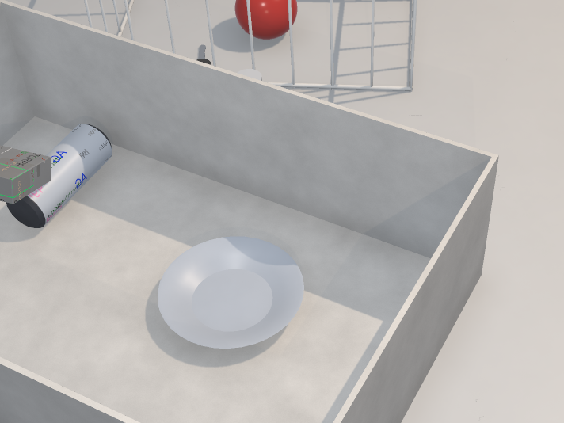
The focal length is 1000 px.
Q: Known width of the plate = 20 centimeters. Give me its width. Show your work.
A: Physical size = 20.0 cm (from the question)
There's nothing to calculate: the width is 20.0 cm.
